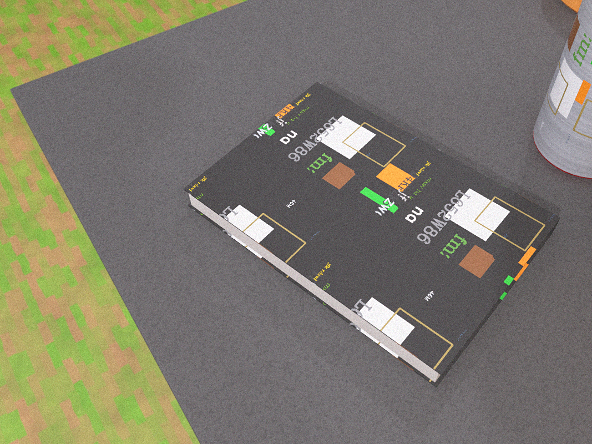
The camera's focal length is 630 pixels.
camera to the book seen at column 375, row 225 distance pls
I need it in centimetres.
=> 36 cm
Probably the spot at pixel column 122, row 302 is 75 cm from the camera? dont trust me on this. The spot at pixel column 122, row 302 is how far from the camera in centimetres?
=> 139 cm
